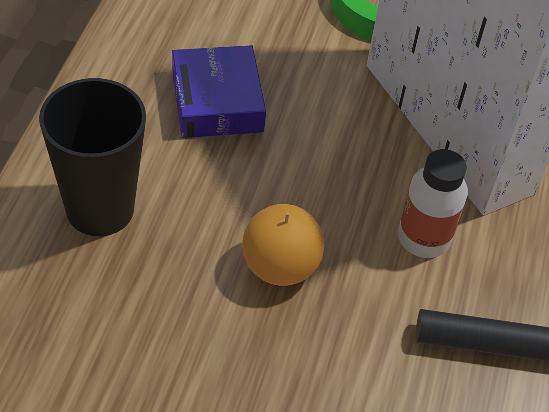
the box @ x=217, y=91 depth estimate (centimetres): 93.6
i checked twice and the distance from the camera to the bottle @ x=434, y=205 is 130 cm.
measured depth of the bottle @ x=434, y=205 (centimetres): 130
